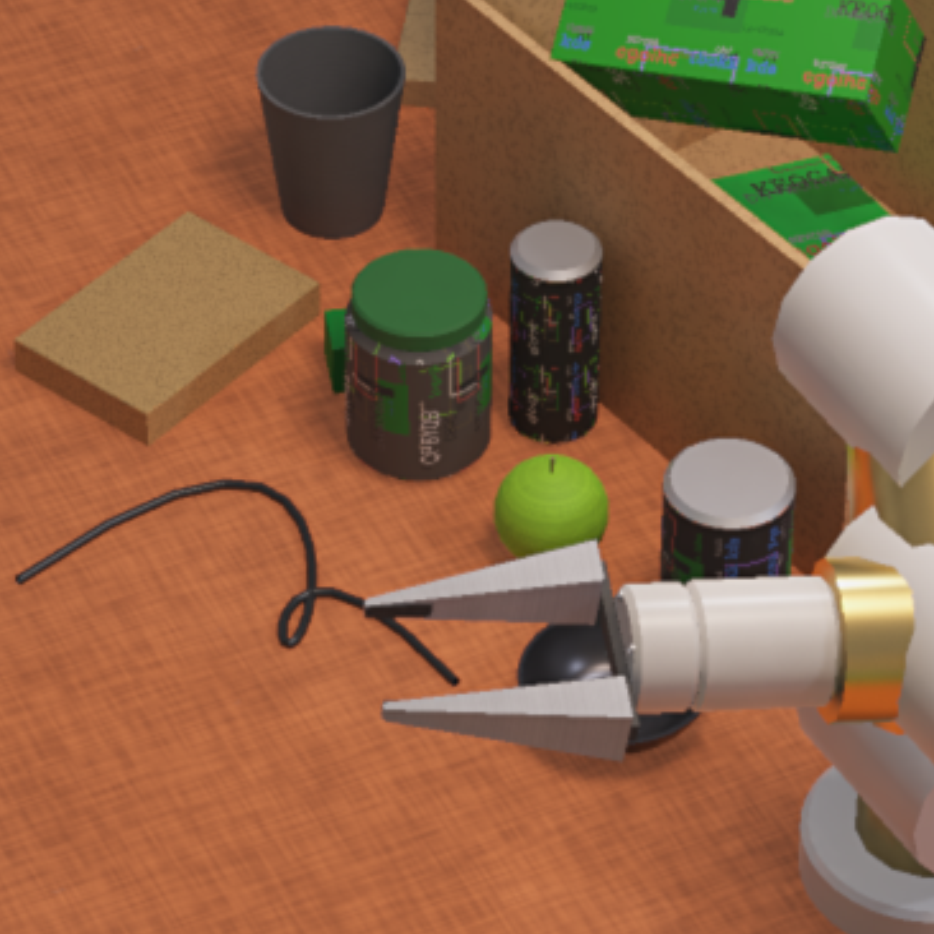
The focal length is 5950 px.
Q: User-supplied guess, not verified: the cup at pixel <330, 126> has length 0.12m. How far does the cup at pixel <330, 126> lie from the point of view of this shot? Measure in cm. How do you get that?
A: True size ≈ 12.9 cm
Endpoints: (330, 26), (330, 238)
Size in pixels = 238 - 26 = 212 px
Distance = focal length × true size / size in pixels = 5950 × 12.9 / 212 = 362.1 cm
